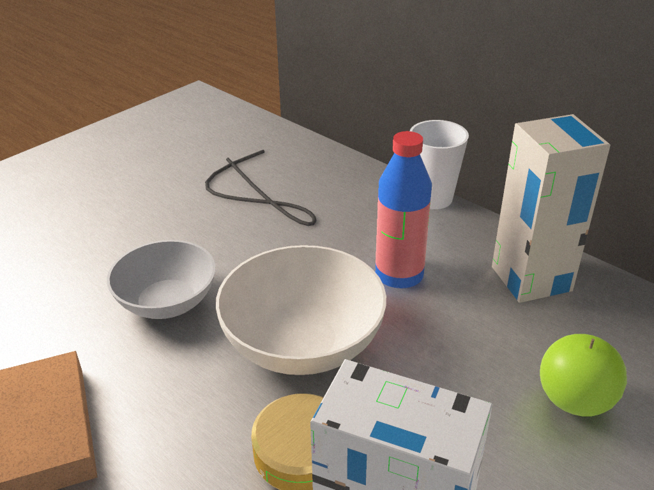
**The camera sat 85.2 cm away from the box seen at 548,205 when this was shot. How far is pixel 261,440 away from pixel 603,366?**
Approximately 35.7 cm.

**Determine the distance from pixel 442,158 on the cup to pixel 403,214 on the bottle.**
Approximately 18.8 cm.

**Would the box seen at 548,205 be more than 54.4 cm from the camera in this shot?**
Yes.

